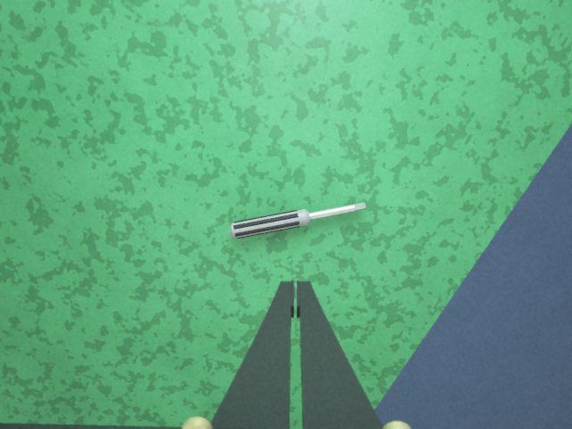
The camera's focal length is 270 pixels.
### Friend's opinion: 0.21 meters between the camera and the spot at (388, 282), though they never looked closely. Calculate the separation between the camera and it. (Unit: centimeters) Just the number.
26.4

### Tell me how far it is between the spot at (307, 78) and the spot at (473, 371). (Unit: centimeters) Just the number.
127.2

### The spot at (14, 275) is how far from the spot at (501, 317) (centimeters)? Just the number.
130

